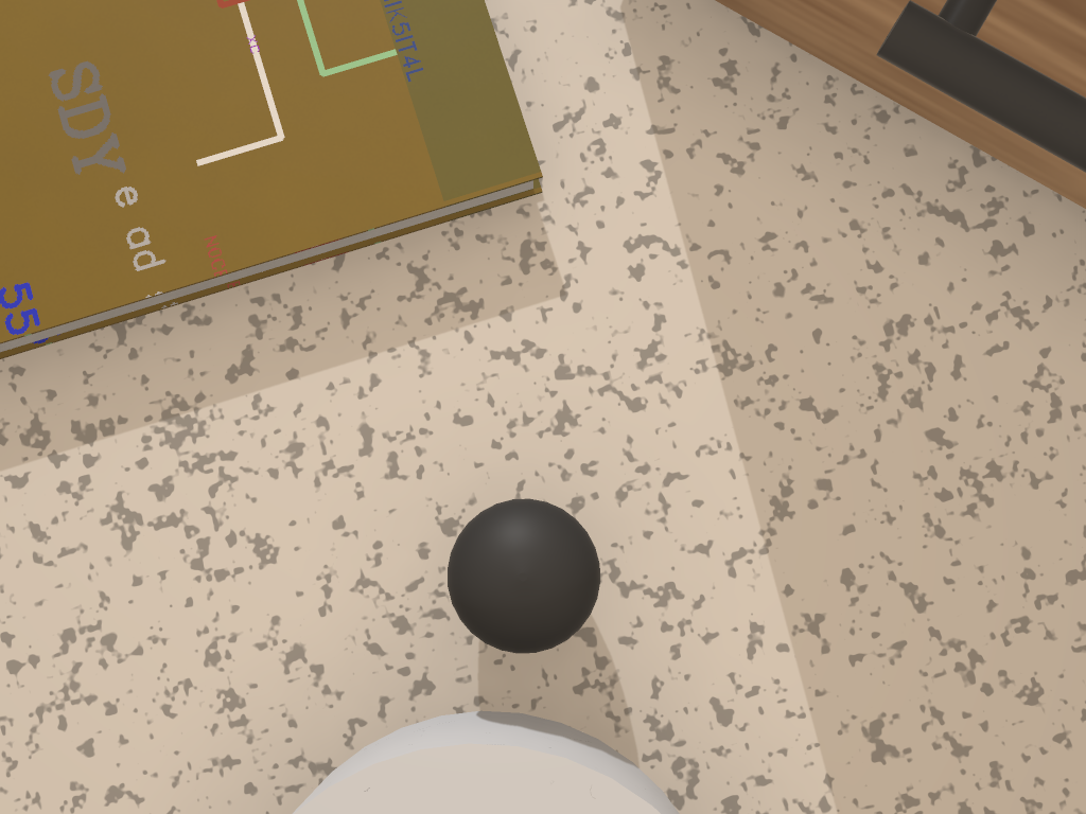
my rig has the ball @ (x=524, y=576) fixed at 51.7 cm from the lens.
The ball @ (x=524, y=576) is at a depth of 51.7 cm.
